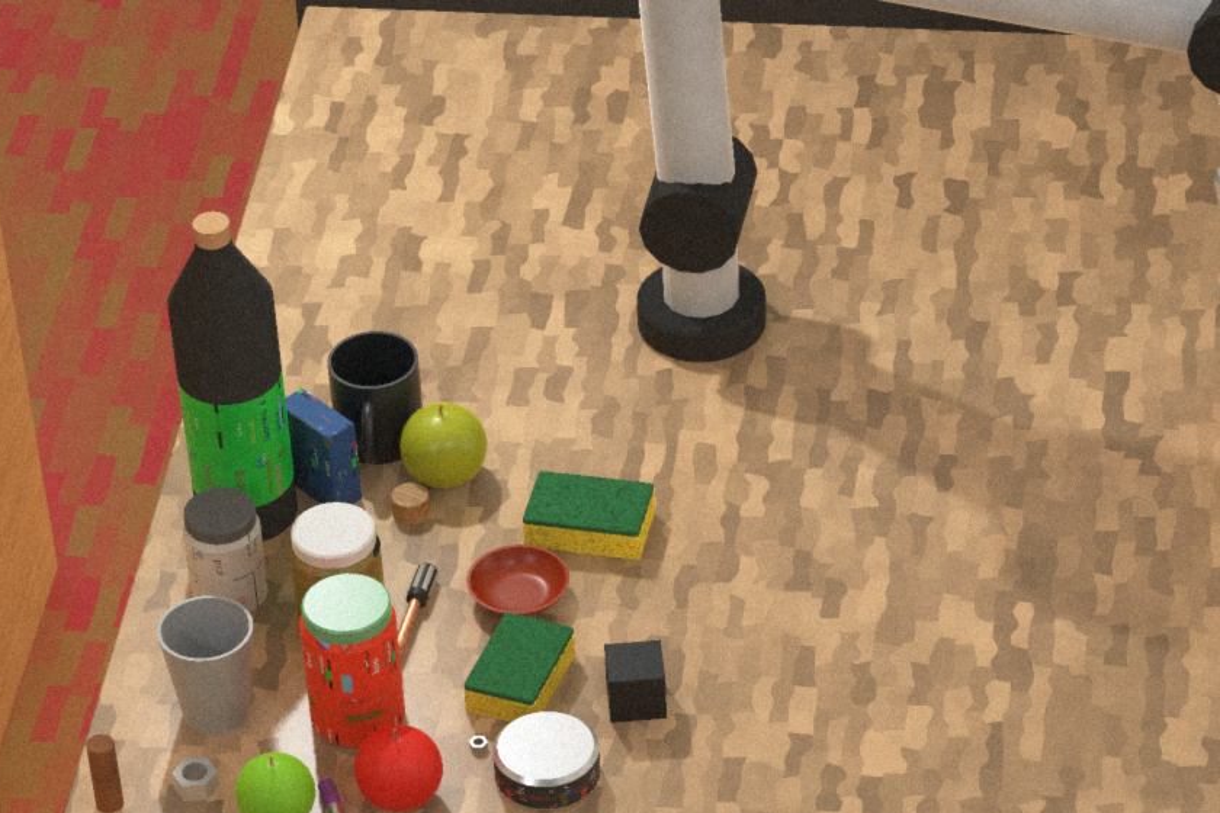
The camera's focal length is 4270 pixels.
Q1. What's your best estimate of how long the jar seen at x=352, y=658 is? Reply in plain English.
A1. The longest visible dimension of the jar seen at x=352, y=658 is 0.14 m.

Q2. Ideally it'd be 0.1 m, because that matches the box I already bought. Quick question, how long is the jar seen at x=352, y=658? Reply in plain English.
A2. Along its longest axis, the jar seen at x=352, y=658 measures 0.14 m.

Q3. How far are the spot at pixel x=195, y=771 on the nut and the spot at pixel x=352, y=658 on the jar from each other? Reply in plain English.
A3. In the real scene, the spot at pixel x=195, y=771 on the nut and the spot at pixel x=352, y=658 on the jar are separated by 0.17 m, point to point.

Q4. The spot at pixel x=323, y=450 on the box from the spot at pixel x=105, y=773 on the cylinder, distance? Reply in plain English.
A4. The direct distance between the spot at pixel x=323, y=450 on the box and the spot at pixel x=105, y=773 on the cylinder works out to 0.4 m.

